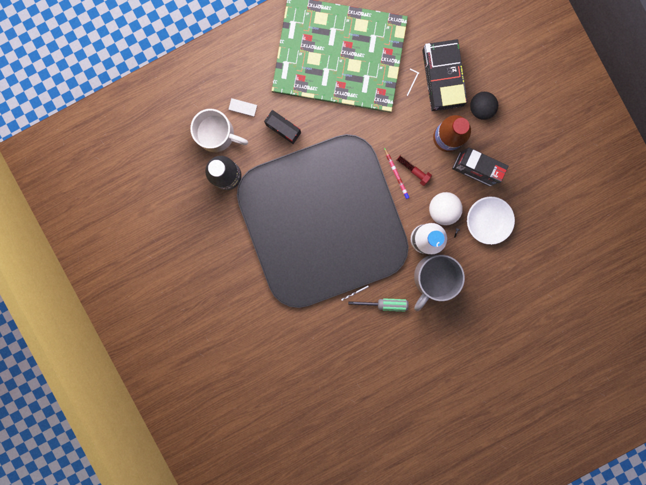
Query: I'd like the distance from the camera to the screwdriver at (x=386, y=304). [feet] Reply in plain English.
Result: The distance from the camera to the screwdriver at (x=386, y=304) is 7.6 ft.
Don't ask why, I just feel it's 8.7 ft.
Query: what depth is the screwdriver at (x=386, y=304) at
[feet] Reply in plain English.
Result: The camera sees the screwdriver at (x=386, y=304) at a depth of 7.6 ft.
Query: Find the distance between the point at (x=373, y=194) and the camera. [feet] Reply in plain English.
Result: The distance from the camera to the point at (x=373, y=194) is 7.7 ft.
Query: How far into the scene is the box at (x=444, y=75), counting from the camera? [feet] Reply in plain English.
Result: The distance between the lens and the box at (x=444, y=75) is 7.4 ft.
